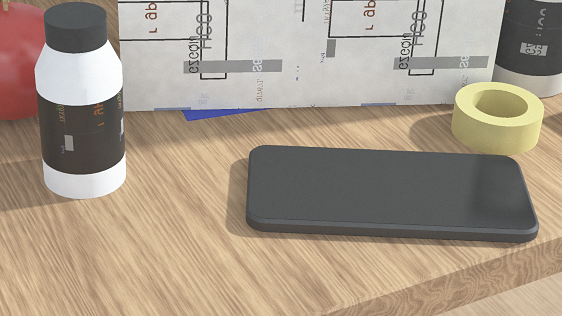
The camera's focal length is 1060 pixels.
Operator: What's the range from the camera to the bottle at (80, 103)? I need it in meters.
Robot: 0.51
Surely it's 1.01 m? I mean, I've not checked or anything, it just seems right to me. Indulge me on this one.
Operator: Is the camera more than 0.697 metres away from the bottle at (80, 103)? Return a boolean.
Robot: false
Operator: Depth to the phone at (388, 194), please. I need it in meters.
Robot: 0.544
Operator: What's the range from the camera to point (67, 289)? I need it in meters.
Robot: 0.482
